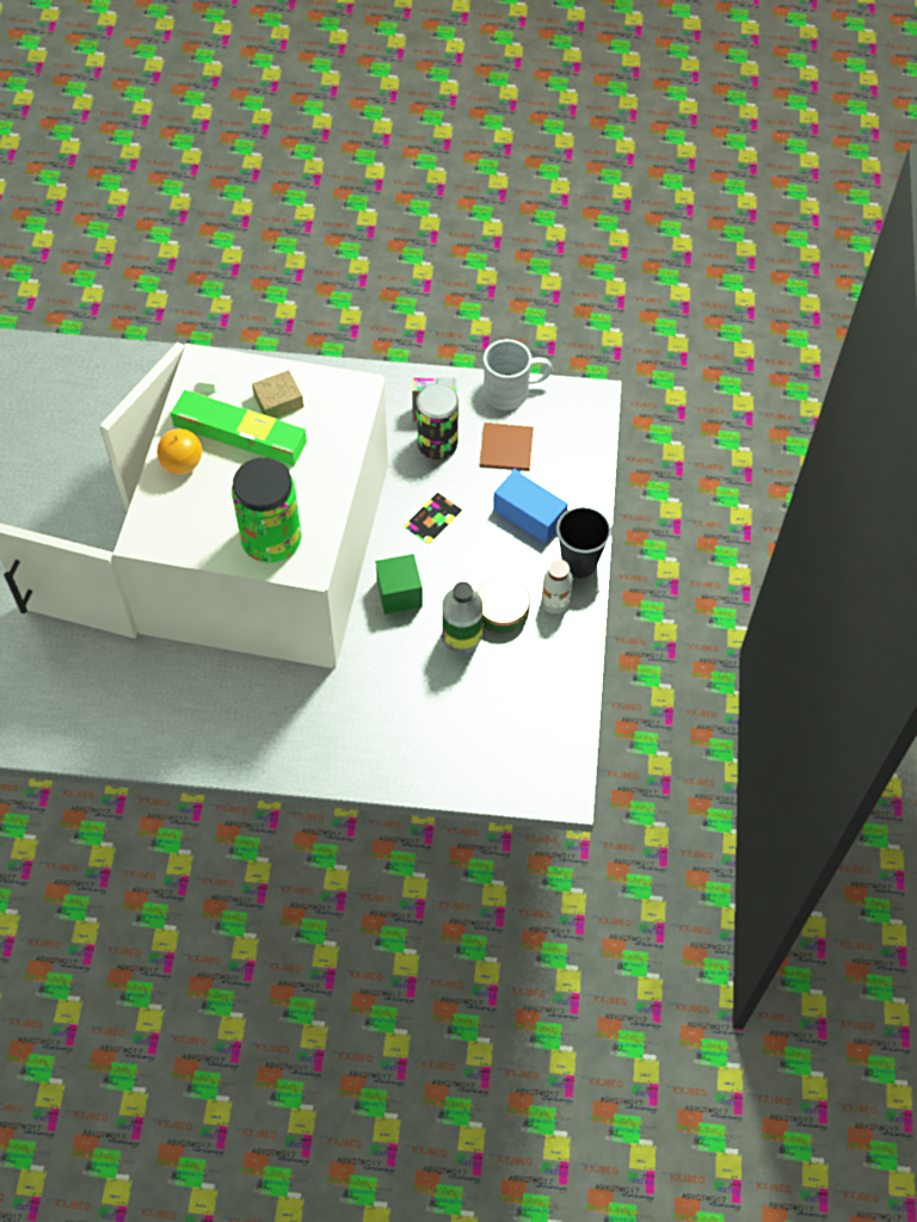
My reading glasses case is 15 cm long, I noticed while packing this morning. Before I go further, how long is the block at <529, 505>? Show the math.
Depth: about 257.7 cm
Edges: (499, 486), (557, 523)
Apparent size = sqrt((557 - 499)^2 + (523 - 486)^2) = 69 px
Focal length: about 1660 px
Physical size = depth * apparent size / focal length = 257.7 * 69 / 1660 = 10.7 cm
